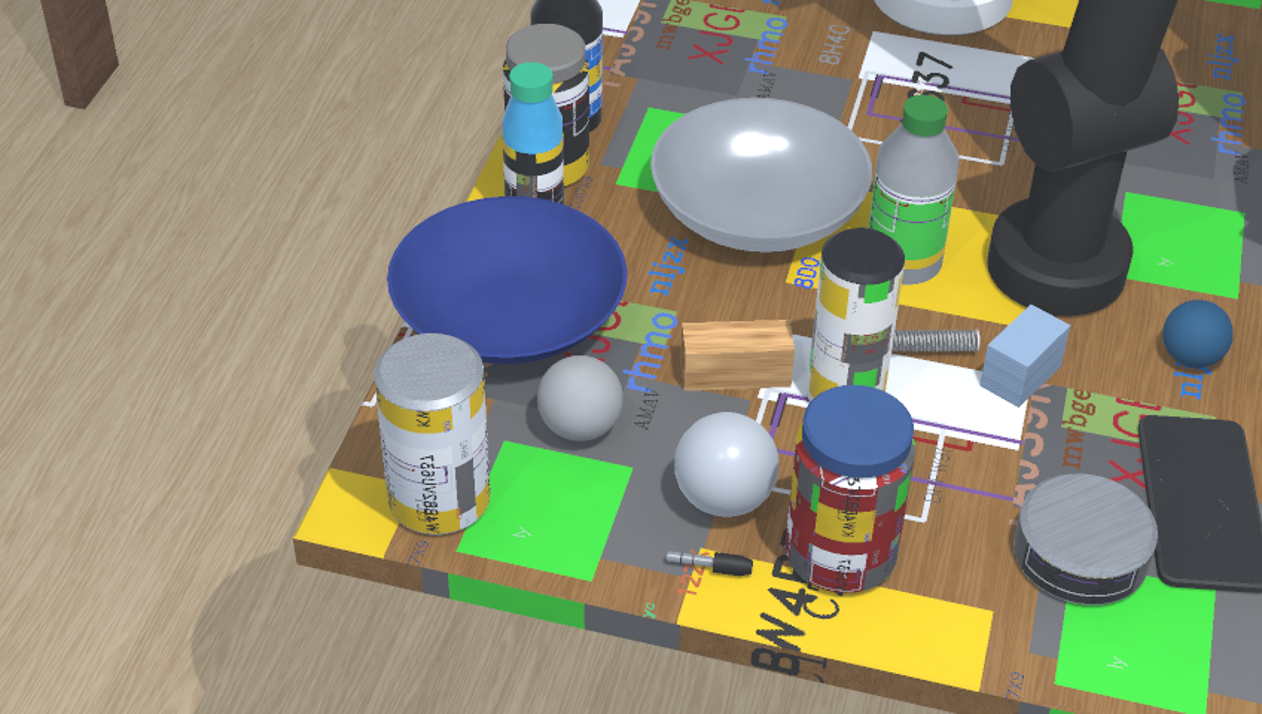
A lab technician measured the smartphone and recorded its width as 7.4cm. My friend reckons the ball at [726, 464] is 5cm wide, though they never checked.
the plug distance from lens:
124cm.
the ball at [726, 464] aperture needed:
6cm.
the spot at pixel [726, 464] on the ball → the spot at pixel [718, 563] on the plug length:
6cm.
